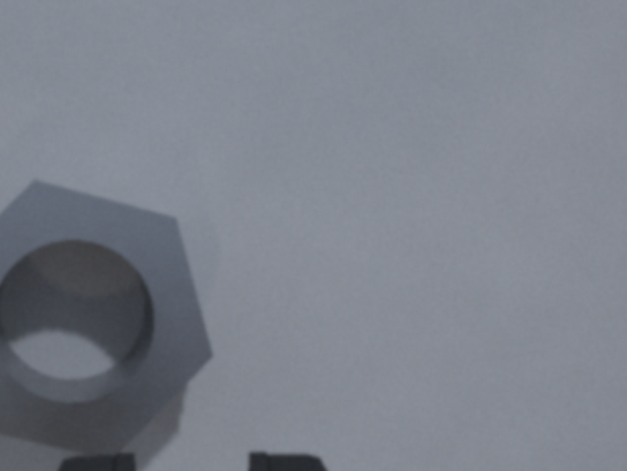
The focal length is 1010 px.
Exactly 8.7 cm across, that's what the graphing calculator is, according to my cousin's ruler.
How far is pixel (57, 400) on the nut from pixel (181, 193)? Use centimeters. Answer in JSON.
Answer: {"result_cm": 4.3}
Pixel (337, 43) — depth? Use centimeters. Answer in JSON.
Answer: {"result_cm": 17.9}
